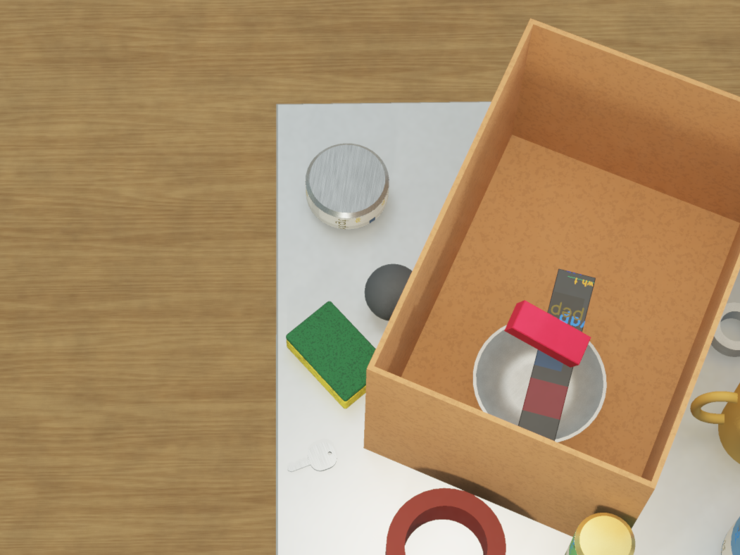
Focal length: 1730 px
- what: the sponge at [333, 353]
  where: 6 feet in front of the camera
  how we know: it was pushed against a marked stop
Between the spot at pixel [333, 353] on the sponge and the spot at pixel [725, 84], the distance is 4 feet.
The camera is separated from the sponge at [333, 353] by 6 feet.
